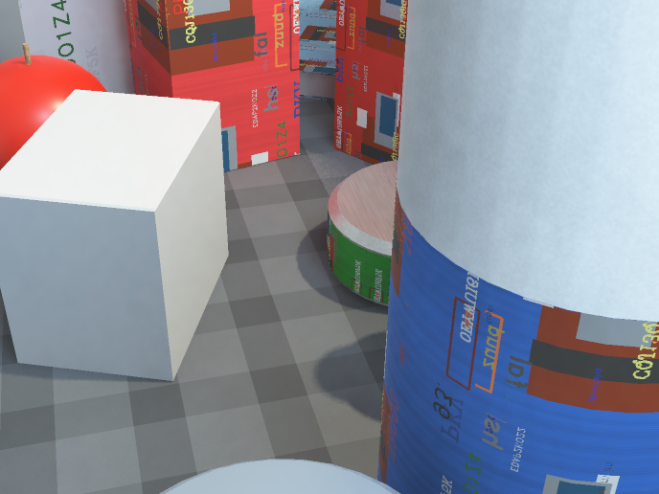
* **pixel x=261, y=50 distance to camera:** 49 cm.
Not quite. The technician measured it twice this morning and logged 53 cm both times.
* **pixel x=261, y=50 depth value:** 53 cm.
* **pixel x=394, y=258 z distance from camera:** 22 cm.
